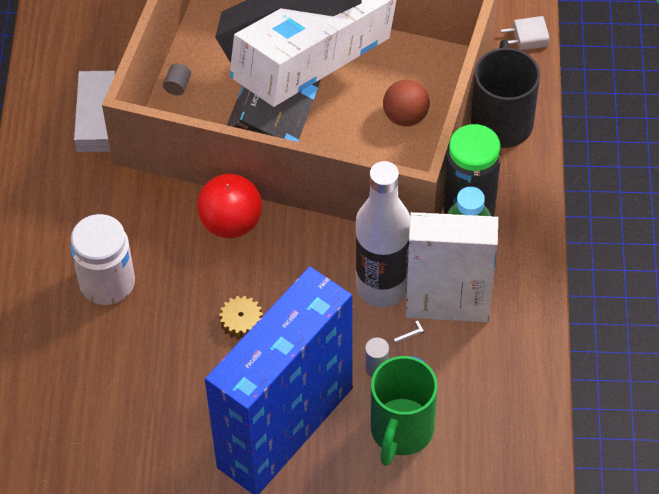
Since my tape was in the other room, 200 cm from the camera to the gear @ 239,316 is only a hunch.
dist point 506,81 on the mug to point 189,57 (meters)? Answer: 0.4 m
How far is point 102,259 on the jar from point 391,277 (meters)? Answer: 0.32 m
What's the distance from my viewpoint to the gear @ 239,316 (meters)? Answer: 2.24 m
